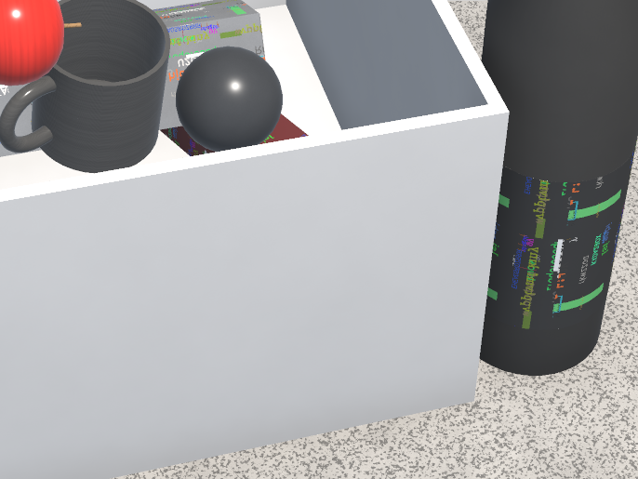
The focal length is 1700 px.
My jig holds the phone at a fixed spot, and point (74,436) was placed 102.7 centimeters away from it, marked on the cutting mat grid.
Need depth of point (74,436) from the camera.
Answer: 102.7 centimeters
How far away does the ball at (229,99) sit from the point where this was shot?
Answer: Approx. 115.6 centimeters
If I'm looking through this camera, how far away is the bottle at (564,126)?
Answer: Approx. 97.7 centimeters
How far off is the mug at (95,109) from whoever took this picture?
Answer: Approx. 111.4 centimeters
